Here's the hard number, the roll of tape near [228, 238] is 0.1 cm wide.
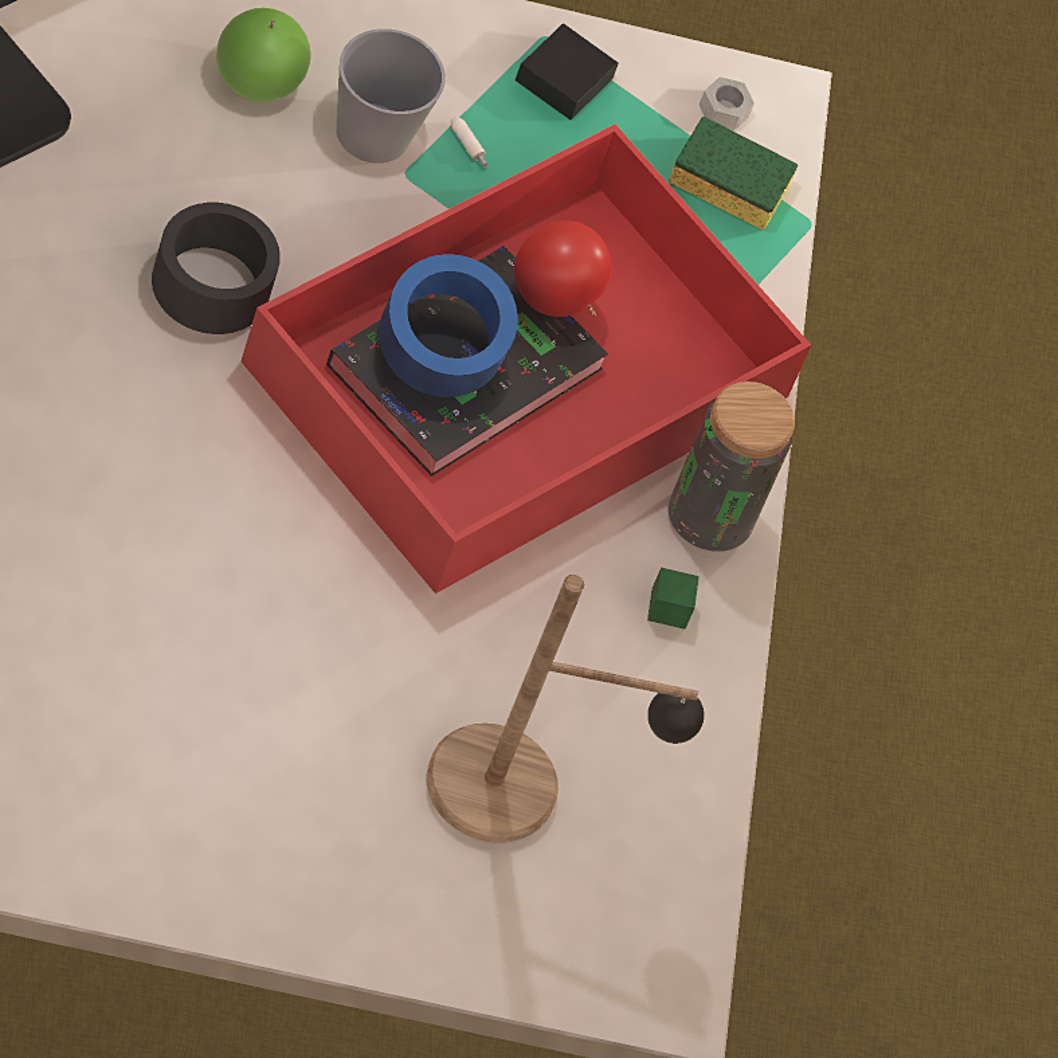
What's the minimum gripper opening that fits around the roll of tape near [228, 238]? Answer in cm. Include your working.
0.1 cm can't be right, so I'll go by the picture.
Depth ~ 443.7 cm
Edge pixels: (159, 252), (272, 284)
Apparent size = sqrt((272 - 159)**2 + (284 - 252)**2) = 117 px
Focal length ~ 5500 px
Actual size = depth * apparent size / focal length = 443.7 * 117 / 5500 = 9.4 cm
